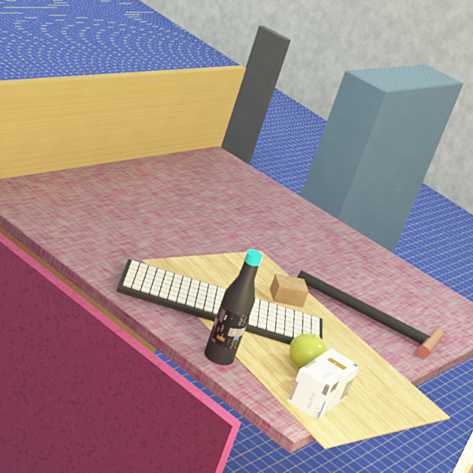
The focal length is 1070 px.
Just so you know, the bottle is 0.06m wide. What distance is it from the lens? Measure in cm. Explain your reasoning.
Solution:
Actual size = 6.0 cm, as given
Edge pixels: (221, 302), (250, 312)
Size in pixels = √((250 − 221)² + (312 − 302)²) = 31 px
Depth = focal length × actual size ÷ size in pixels = 1070 × 6.0 ÷ 31 = 207.1 cm
